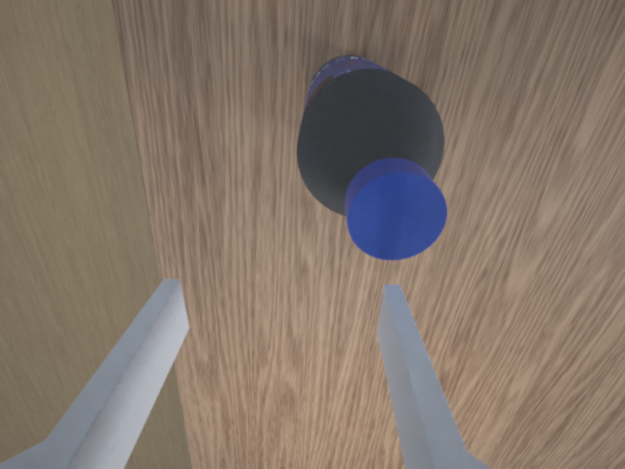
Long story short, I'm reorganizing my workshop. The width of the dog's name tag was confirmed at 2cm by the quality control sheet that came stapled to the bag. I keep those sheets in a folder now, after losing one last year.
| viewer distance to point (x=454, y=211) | 34.7cm |
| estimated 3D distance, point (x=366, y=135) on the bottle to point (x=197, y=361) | 43.1cm |
